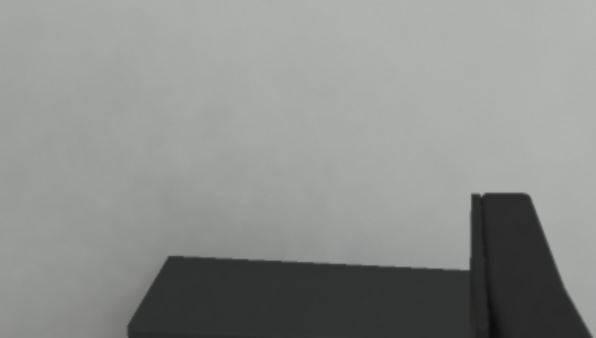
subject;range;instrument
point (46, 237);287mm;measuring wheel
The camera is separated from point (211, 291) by 263mm.
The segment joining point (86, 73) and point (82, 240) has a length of 56mm.
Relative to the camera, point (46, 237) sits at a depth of 287mm.
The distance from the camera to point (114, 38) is 255mm.
